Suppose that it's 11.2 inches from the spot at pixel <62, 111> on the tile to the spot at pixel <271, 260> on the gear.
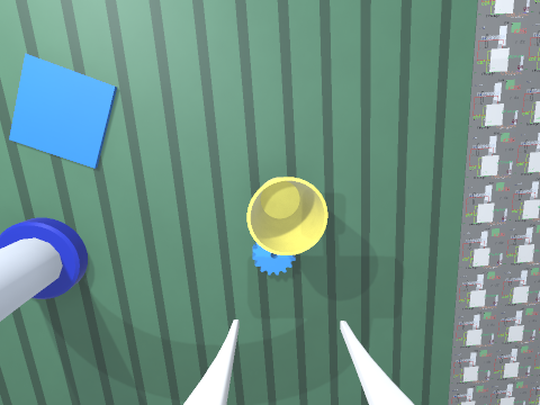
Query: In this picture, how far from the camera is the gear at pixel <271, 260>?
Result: ~14.4 inches
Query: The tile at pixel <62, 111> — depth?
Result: ~12.9 inches
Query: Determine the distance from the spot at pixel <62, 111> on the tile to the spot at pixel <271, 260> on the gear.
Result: 11.2 inches
